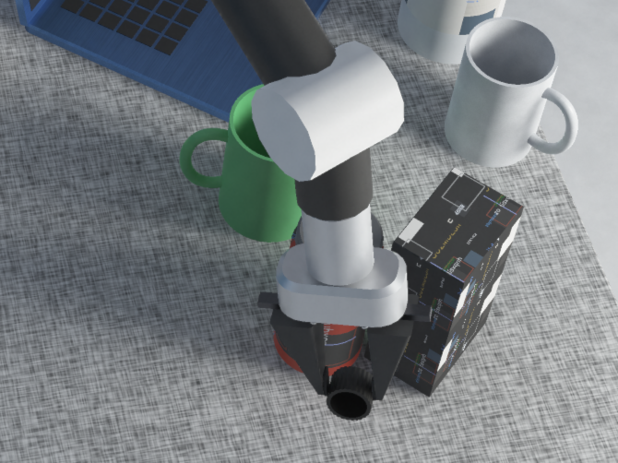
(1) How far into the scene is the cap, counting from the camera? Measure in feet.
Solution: 4.9
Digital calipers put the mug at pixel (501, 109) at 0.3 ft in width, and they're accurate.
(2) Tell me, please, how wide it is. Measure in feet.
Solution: 0.3
